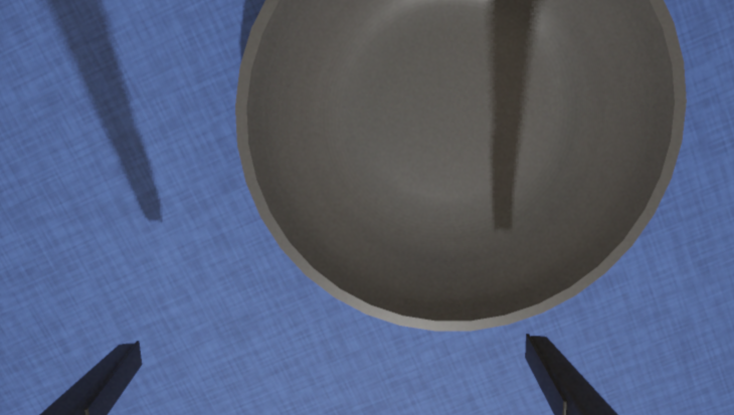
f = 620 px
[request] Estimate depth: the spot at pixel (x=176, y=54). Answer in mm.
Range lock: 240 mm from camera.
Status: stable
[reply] 240 mm
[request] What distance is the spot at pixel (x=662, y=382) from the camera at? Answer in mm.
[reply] 274 mm
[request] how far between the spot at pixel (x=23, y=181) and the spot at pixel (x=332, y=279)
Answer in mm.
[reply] 134 mm
